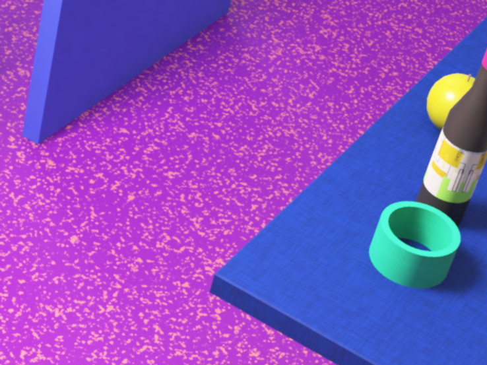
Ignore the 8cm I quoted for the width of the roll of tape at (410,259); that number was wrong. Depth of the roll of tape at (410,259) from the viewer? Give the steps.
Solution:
Real span ≈ 9.1 cm
Edges: (376, 229), (452, 260)
Span in the image = √((452 - 376)² + (260 - 229)²) = 82 px
Focal length ≈ 1500 px
Distance from the camera = focal length · real span / span in the image = 1500 · 9.1 / 82 = 166.5 cm
